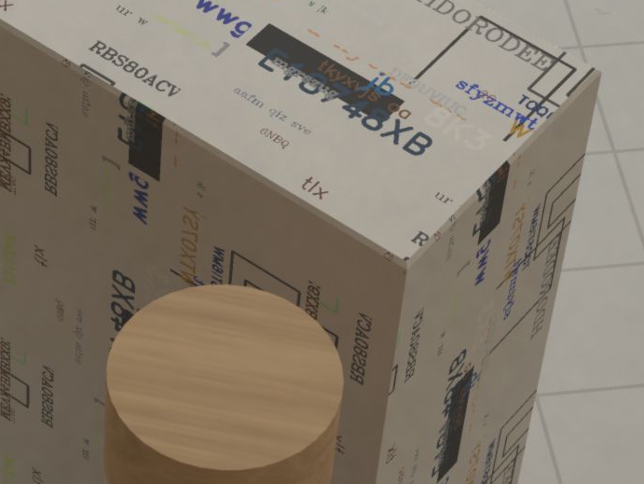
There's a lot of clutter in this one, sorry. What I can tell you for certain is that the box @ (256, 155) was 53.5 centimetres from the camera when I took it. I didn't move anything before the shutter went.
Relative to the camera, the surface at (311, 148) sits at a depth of 53.7 centimetres.
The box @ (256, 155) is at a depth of 53.5 centimetres.
